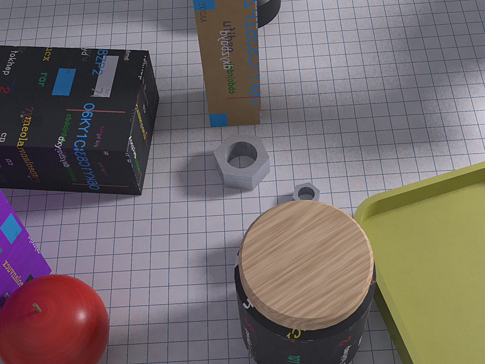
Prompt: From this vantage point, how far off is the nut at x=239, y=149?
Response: around 58.1 cm

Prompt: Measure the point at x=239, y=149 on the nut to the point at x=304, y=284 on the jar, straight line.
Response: around 19.4 cm

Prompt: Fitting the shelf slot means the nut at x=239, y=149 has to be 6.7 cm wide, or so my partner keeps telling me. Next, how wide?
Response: around 4.2 cm

